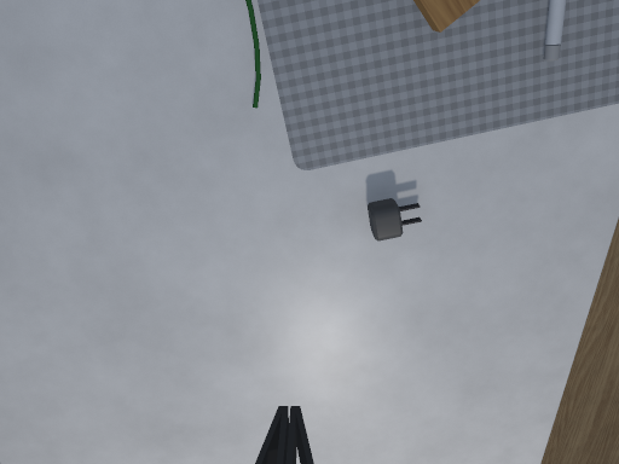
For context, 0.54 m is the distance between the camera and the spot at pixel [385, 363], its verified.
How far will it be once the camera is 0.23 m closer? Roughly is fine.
That would be 0.31 m.

